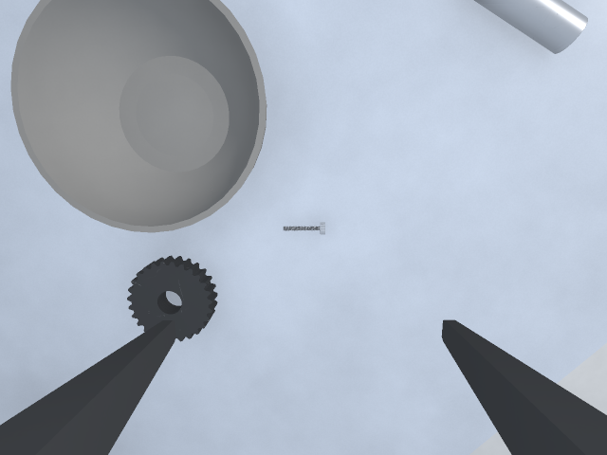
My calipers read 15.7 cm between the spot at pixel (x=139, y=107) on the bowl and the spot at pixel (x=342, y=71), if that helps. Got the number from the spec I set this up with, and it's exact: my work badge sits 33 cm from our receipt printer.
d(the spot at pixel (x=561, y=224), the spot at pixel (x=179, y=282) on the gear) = 31 cm
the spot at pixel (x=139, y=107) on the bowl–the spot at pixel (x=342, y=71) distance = 15.7 cm
